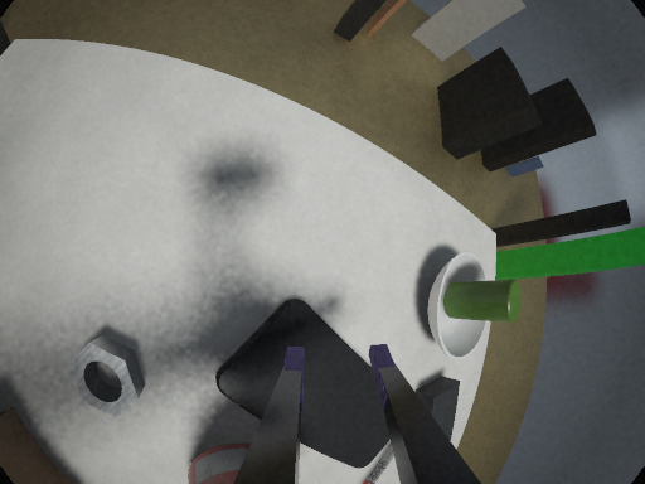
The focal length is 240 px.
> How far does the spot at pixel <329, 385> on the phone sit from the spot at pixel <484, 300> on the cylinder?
5.6 inches.
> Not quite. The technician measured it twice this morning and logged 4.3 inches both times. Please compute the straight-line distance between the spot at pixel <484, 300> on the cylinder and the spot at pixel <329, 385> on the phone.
4.3 inches.
